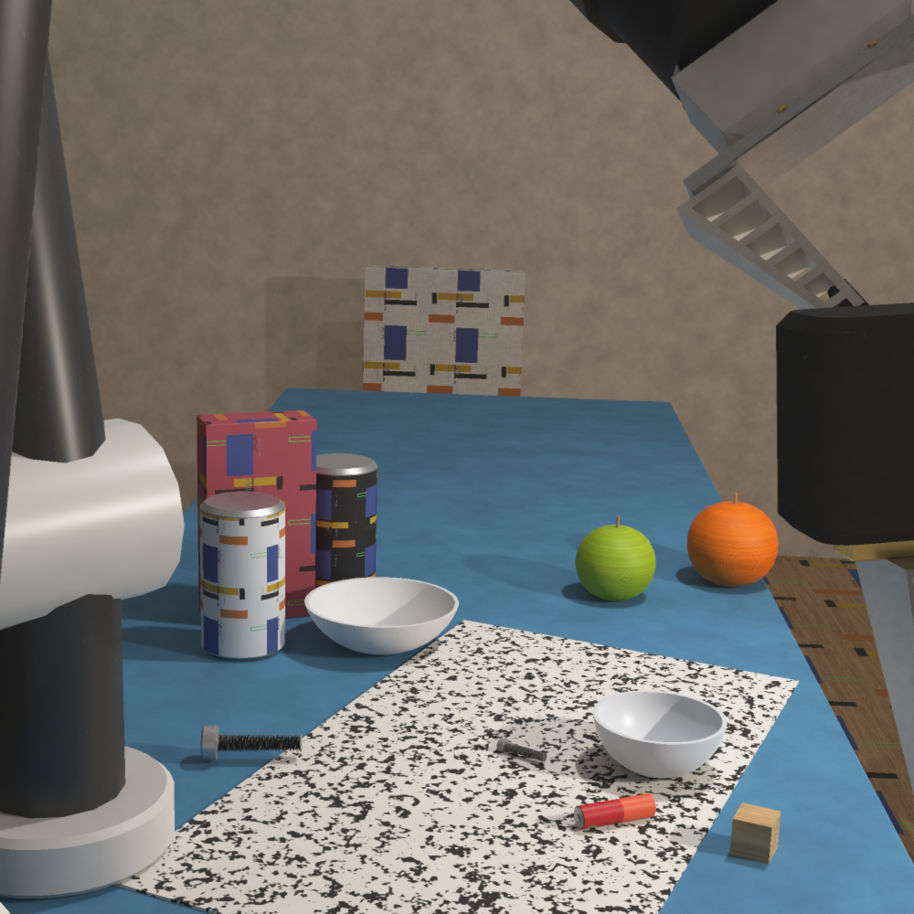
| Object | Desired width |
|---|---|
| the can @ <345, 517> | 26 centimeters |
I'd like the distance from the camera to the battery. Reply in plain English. 89 centimeters or so.
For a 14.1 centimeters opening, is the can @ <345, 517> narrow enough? yes
